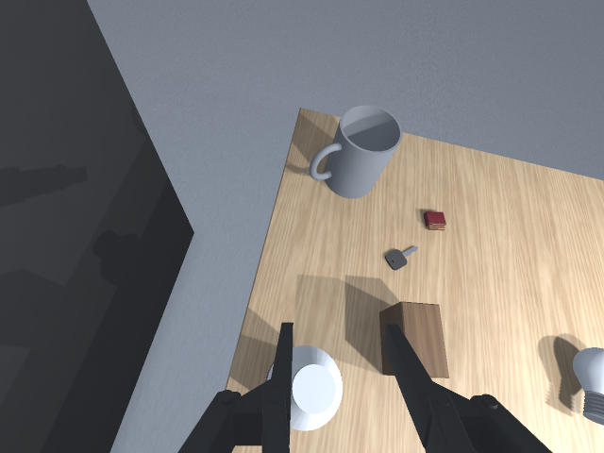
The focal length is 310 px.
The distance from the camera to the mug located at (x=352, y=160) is 38.1 cm.
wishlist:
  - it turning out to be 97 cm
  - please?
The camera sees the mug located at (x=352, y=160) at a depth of 38.1 cm.
